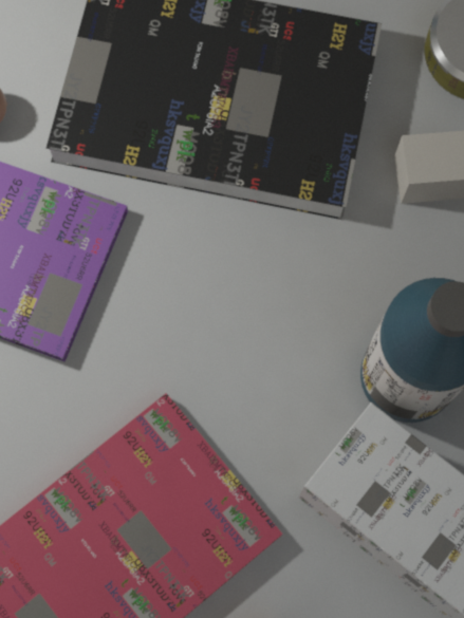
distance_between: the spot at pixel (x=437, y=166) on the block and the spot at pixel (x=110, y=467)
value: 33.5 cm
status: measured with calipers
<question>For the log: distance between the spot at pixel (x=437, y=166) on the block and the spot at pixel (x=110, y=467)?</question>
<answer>33.5 cm</answer>
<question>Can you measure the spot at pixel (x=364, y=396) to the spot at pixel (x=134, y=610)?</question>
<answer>23.1 cm</answer>
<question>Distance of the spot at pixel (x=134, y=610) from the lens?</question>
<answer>81.2 cm</answer>
